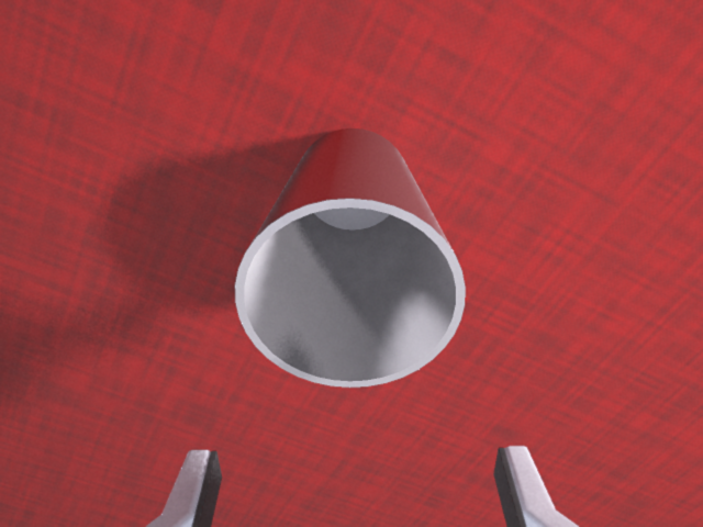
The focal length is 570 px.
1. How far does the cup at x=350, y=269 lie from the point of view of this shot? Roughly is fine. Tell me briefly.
Approximately 0.27 m.
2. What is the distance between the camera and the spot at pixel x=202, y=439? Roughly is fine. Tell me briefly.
Around 0.38 m.
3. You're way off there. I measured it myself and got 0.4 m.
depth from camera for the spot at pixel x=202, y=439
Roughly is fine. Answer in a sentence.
That's 0.4 m.
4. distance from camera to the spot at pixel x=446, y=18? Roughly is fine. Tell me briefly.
Depth: 0.26 m.
